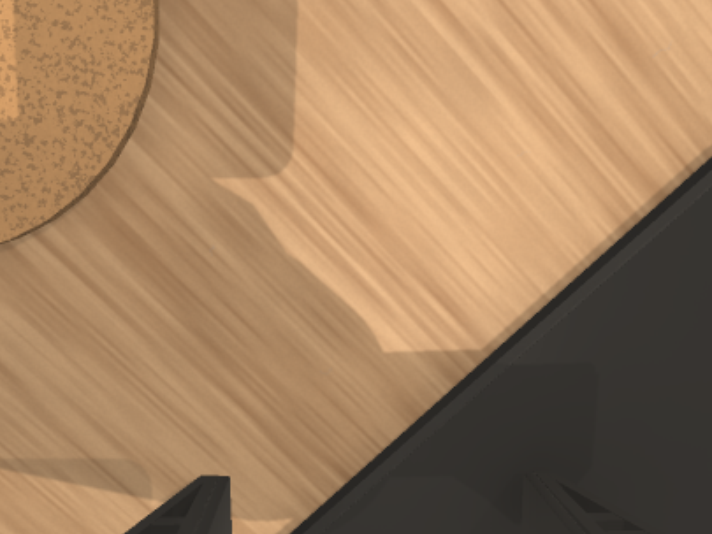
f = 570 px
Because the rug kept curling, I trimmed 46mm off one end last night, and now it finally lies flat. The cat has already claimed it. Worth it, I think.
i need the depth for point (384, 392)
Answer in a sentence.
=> The camera is 128mm from point (384, 392).
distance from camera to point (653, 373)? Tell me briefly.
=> Close to 124mm.
